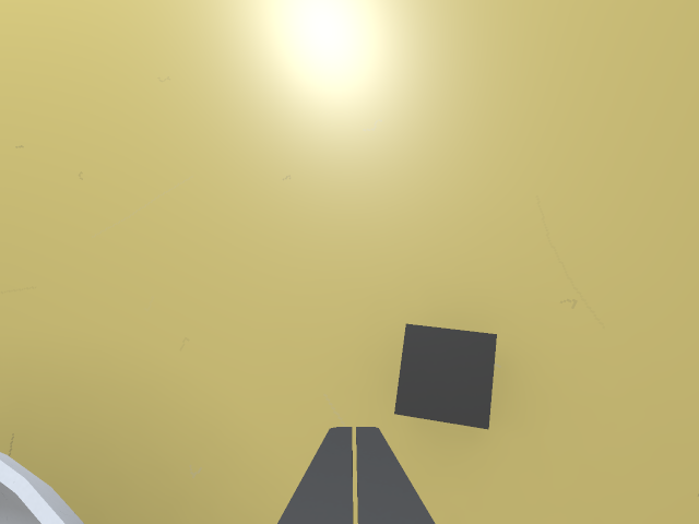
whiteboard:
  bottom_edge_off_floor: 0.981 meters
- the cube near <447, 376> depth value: 0.105 meters
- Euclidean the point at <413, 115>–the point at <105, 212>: 0.094 meters
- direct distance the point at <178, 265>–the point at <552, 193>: 0.099 meters
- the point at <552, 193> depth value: 0.128 meters
